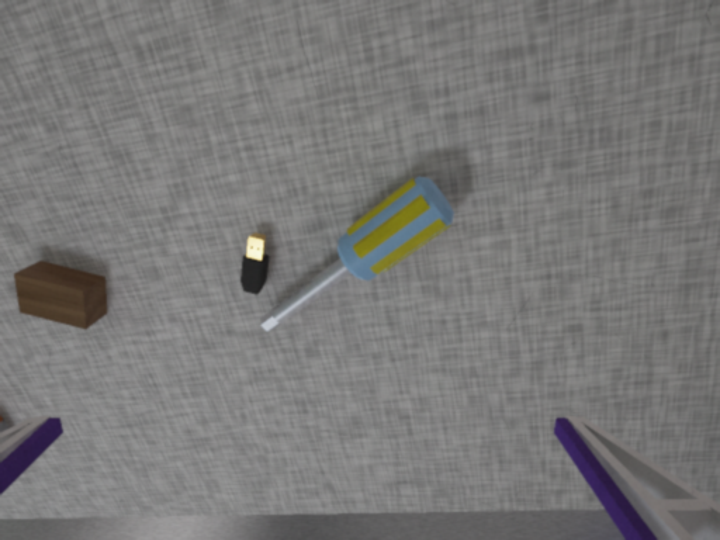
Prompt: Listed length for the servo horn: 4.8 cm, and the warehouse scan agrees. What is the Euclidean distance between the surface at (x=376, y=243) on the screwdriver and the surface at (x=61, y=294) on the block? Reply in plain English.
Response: About 18.6 cm, straight-line.

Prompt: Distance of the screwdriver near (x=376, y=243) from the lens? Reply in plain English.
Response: 20.1 cm, roughly.

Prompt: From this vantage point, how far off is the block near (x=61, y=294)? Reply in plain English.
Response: Approximately 24.8 cm.

